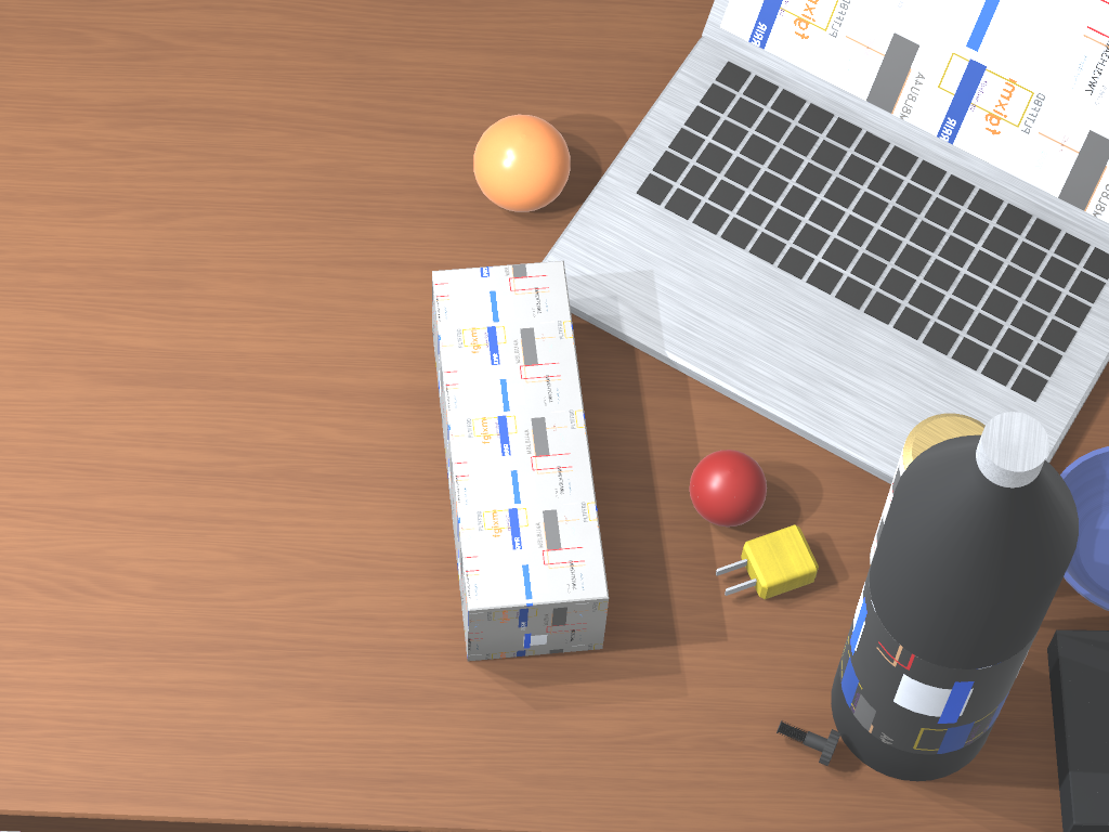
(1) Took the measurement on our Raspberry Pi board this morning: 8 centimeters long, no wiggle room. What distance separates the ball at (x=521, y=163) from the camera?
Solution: around 161 centimeters
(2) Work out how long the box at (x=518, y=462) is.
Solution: around 22 centimeters
